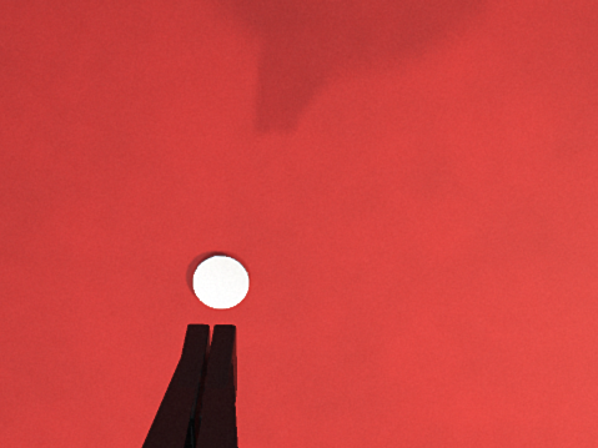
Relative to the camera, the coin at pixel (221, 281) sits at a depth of 24.3 centimeters.
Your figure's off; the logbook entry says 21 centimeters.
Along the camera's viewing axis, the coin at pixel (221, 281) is 21 centimeters out.
